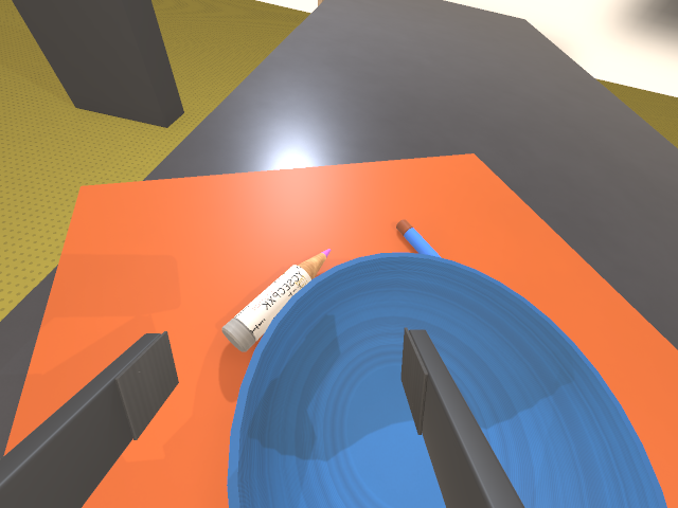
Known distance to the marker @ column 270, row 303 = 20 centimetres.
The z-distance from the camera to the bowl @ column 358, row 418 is 17.9 centimetres.
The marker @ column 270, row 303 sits 20 centimetres from the camera.
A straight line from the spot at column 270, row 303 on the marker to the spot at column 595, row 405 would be 20.8 centimetres long.
